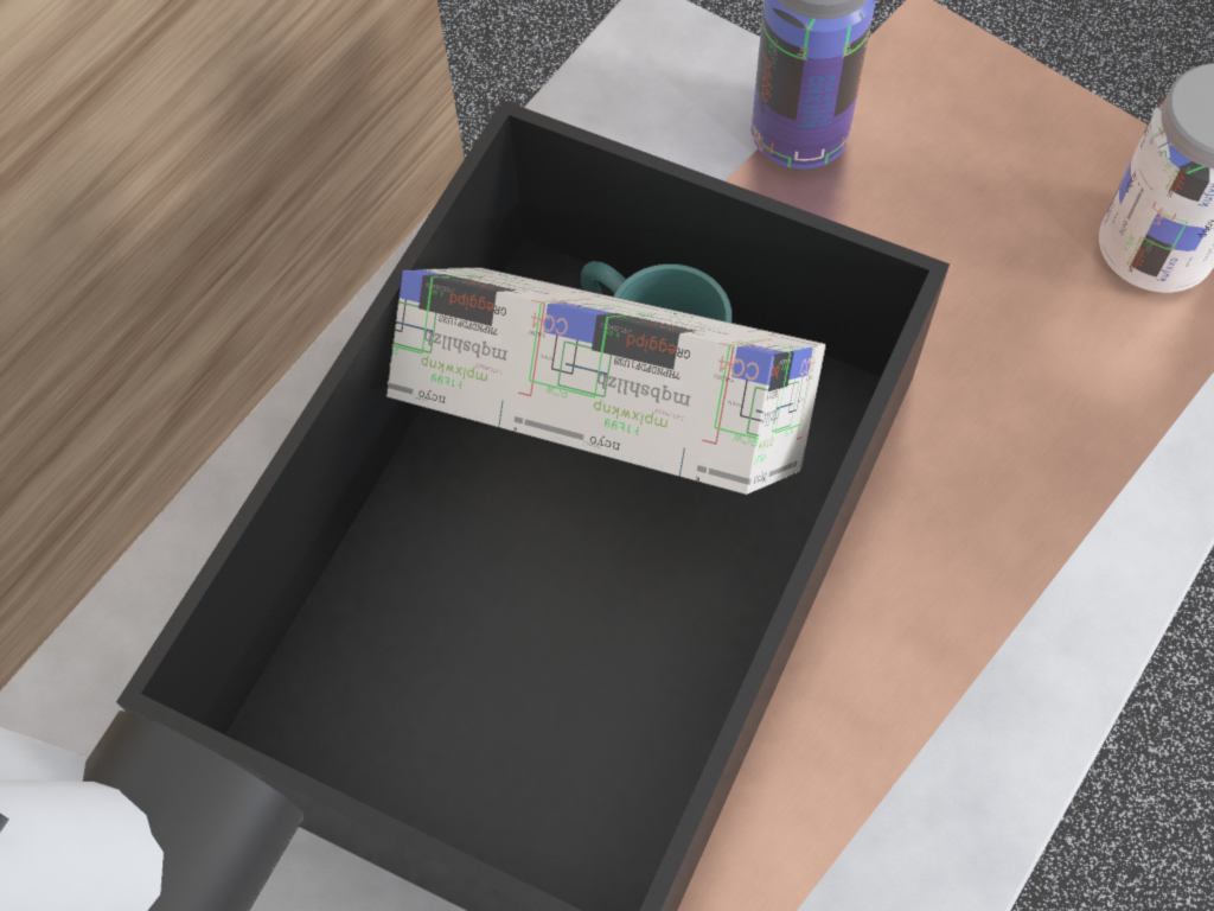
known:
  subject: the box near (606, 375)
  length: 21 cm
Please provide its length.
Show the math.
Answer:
True size = 21.0 cm (from the question)
There's nothing to calculate: the length is 21.0 cm.
